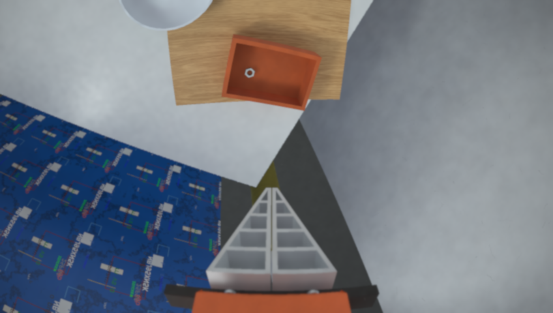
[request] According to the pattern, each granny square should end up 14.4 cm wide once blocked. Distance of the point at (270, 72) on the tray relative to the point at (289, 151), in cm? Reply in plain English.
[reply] roughly 116.7 cm
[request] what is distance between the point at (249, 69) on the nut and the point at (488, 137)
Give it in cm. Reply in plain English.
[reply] Around 39.9 cm, point to point.
